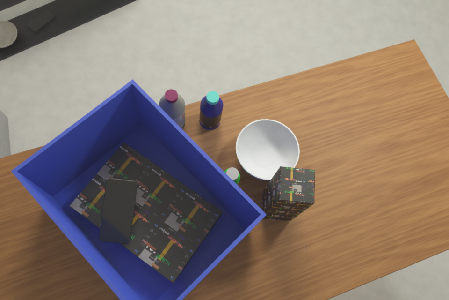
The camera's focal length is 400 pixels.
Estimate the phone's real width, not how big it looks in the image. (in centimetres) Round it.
around 7 centimetres

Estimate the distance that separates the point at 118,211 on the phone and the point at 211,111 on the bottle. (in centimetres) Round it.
around 32 centimetres

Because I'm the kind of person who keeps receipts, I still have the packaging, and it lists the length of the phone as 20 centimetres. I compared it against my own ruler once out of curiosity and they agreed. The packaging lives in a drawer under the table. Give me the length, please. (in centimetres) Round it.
20 centimetres

